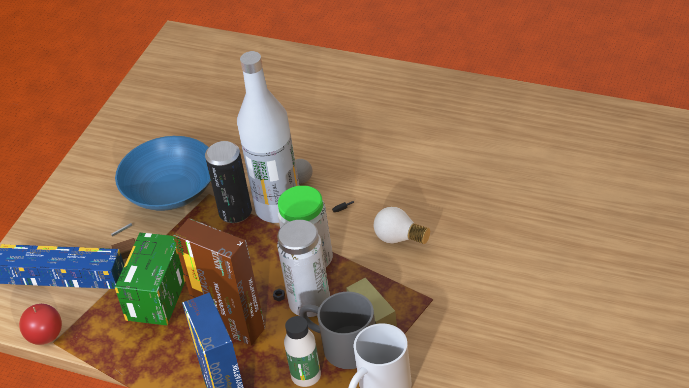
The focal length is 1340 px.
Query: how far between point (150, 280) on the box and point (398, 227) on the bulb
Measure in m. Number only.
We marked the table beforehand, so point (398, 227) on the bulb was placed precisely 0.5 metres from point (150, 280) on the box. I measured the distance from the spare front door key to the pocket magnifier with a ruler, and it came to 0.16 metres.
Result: 0.5
